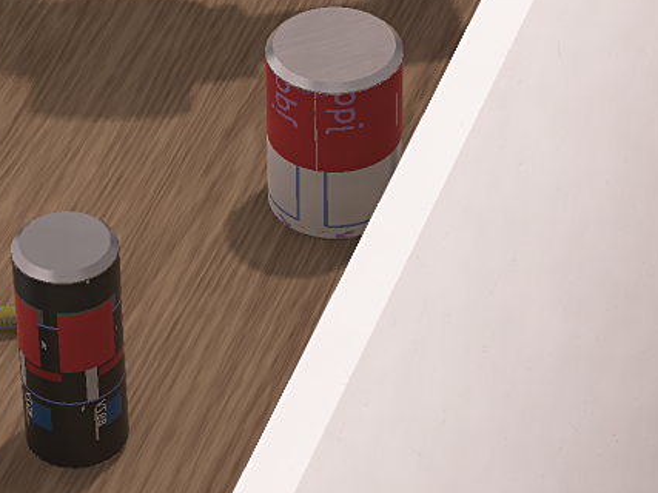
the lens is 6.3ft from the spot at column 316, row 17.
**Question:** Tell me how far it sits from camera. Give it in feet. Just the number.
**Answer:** 6.3

